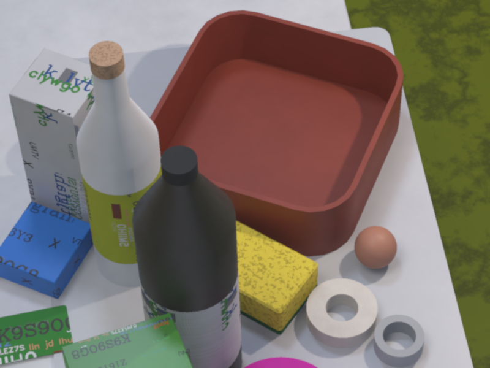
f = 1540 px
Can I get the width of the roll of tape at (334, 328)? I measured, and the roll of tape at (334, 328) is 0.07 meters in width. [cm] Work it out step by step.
Actual span = 7.0 cm (your figure)
So the width is 7.0 cm.
